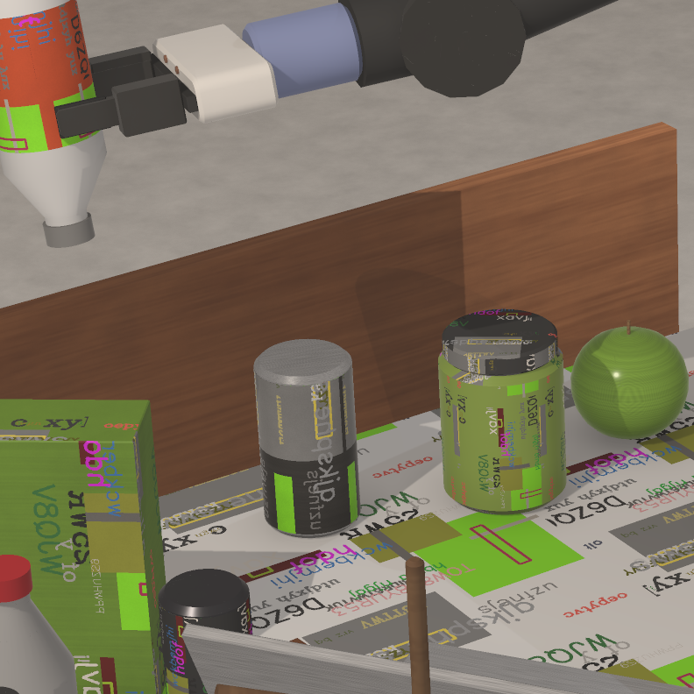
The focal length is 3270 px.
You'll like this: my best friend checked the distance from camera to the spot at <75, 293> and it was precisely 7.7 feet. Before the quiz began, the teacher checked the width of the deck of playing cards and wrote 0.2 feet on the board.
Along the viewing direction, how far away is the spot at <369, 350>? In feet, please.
8.2
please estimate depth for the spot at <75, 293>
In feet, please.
7.7
